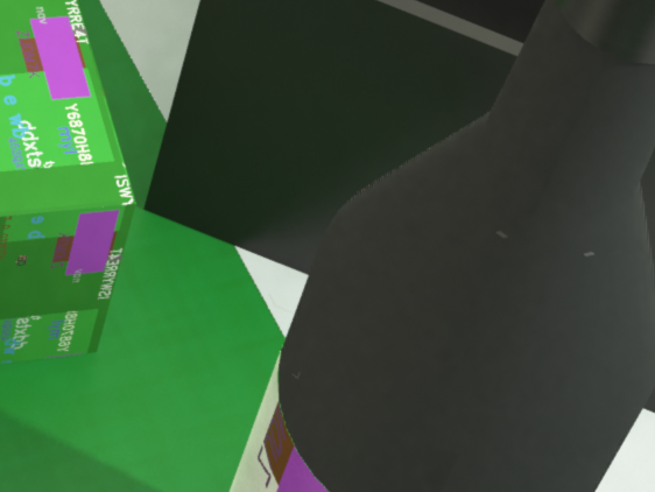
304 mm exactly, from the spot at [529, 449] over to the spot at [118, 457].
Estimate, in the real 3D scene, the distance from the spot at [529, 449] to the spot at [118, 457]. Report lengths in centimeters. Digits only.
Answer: 30.4
